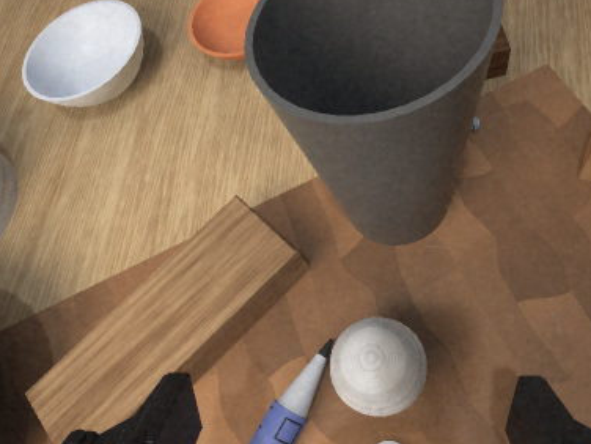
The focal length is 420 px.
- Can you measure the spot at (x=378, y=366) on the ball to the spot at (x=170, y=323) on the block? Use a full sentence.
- Taking depth into account, the spot at (x=378, y=366) on the ball and the spot at (x=170, y=323) on the block are 0.109 m apart.
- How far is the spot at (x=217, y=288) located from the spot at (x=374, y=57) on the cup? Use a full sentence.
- The vector from the spot at (x=374, y=57) on the cup to the spot at (x=217, y=288) has a length of 0.131 m.
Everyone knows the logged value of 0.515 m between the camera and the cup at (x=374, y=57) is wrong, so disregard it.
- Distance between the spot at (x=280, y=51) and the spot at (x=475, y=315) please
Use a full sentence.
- In the real scene, the spot at (x=280, y=51) and the spot at (x=475, y=315) are separated by 0.144 m, point to point.
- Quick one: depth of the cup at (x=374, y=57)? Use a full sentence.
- Relative to the camera, the cup at (x=374, y=57) sits at a depth of 0.198 m.
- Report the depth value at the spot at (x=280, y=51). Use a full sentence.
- Measured from the camera, the spot at (x=280, y=51) is 0.172 m away.
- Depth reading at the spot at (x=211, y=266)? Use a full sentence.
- In camera coordinates, the spot at (x=211, y=266) has a depth of 0.221 m.
